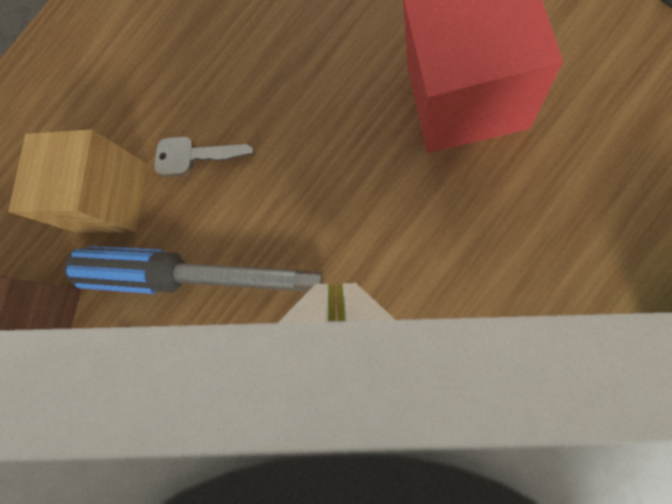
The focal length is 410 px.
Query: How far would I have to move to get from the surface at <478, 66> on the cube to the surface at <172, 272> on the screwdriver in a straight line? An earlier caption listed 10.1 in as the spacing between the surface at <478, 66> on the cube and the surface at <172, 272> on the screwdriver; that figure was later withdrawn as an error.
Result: 5.3 in
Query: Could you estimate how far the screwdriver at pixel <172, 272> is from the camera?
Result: 6.5 in
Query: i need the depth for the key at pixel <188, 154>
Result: 7.4 in
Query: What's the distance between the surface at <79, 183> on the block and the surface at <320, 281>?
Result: 4 in
